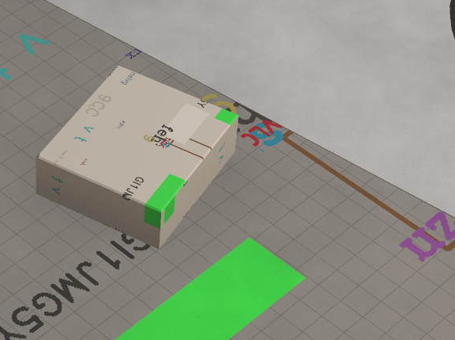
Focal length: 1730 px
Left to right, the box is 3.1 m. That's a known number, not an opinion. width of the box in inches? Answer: It looks closer to 3.1 inches, so I'd double-check that 3.1 m.
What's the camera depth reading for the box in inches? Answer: I'd say 34.7 inches.
